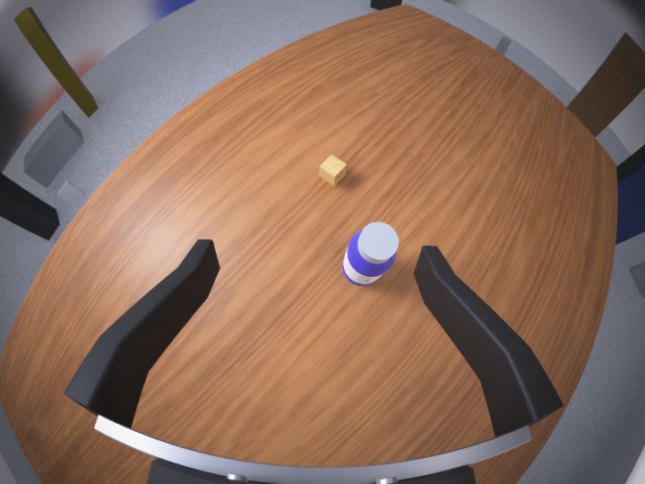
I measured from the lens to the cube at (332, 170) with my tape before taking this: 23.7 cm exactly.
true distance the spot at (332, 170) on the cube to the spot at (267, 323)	15 cm
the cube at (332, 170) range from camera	23.7 cm
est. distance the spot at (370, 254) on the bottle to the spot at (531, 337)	22.5 cm
